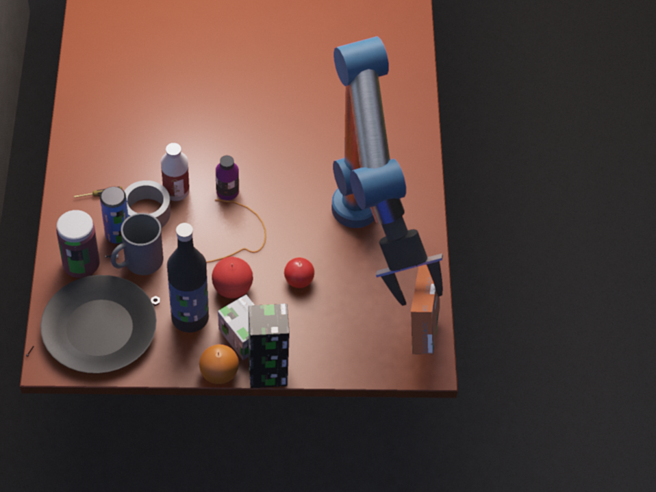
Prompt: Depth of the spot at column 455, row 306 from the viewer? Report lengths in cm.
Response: Approx. 417 cm

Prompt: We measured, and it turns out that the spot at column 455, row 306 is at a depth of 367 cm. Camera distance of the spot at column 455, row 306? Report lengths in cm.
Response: 367 cm

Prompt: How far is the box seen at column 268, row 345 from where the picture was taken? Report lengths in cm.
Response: Approx. 249 cm

